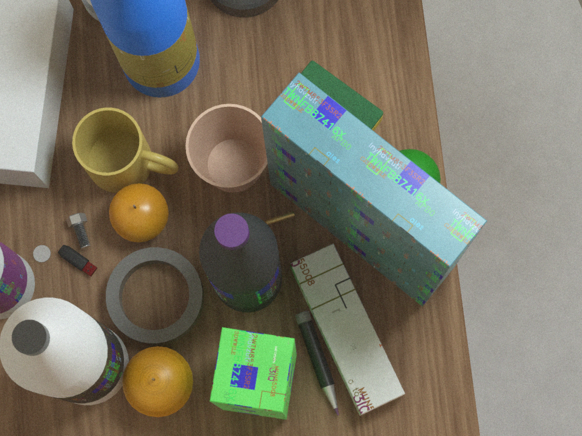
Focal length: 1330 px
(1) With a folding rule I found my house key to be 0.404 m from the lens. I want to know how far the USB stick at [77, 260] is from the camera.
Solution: 1.463 m
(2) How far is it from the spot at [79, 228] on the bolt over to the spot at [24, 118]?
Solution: 0.136 m
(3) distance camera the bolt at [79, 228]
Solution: 1.465 m
